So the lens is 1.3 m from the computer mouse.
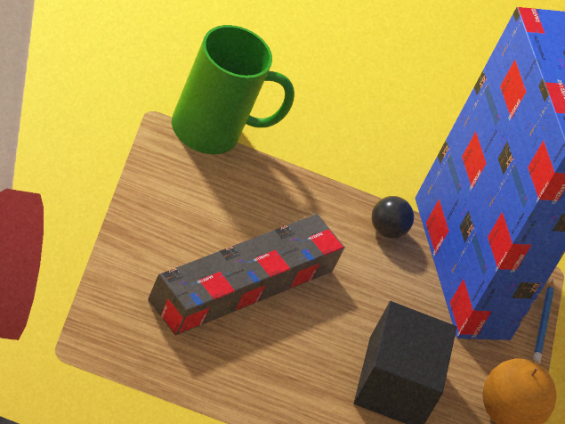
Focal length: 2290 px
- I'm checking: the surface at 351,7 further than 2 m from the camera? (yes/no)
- Yes.
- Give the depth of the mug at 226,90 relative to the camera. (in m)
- The camera is 2.23 m from the mug at 226,90.
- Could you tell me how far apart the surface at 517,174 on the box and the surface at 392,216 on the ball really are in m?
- They're about 0.18 m apart.
